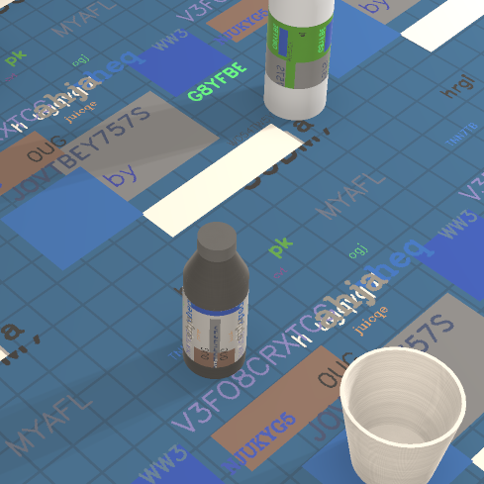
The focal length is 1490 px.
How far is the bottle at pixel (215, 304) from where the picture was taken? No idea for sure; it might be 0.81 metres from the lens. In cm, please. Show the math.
True span ≈ 5.0 cm
Opposite edges: (183, 300), (247, 300)
Span in the image = 247 − 183 = 64 px
Distance = focal length × true span ÷ span in the image = 1490 × 5.0 ÷ 64 = 116.4 cm
